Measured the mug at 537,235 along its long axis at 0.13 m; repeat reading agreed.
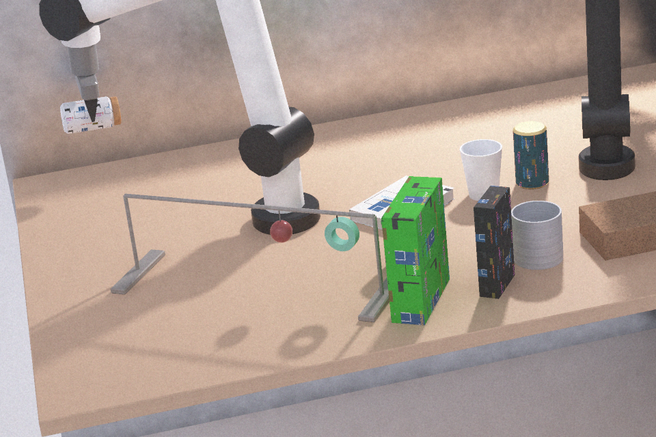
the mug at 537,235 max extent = 0.13 m
